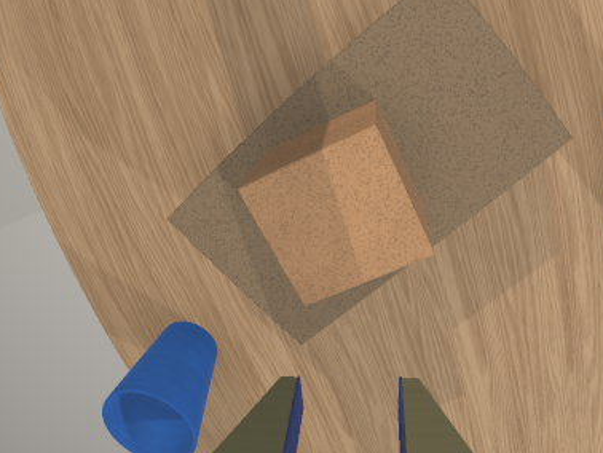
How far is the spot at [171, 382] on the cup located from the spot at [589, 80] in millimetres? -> Approximately 387 mm
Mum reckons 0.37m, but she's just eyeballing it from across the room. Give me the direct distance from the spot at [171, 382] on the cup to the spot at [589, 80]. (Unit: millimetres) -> Approximately 387 mm
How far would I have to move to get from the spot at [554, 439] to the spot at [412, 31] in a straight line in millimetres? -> Approximately 439 mm
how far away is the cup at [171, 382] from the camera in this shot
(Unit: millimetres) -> Approximately 377 mm
